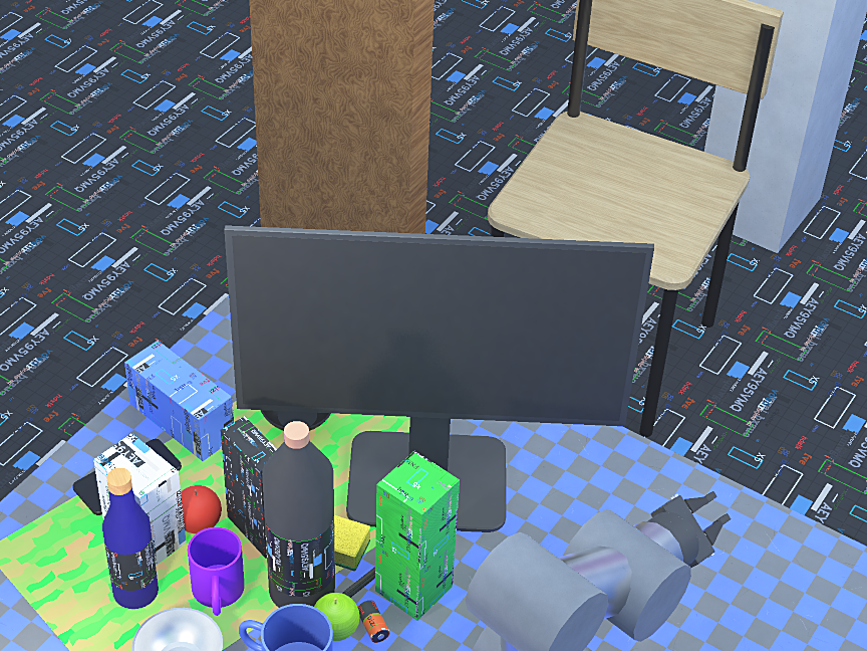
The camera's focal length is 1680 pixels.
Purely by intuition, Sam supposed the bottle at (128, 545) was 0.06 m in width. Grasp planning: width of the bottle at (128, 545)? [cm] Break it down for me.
Distance ≈ 211.9 cm
Opposite edges: (105, 541), (150, 534)
Size in the image = √((150 − 105)² + (541 − 534)²) = 46 px
Real size = distance × size in the image ÷ focal length = 211.9 × 46 ÷ 1680 = 5.8 cm
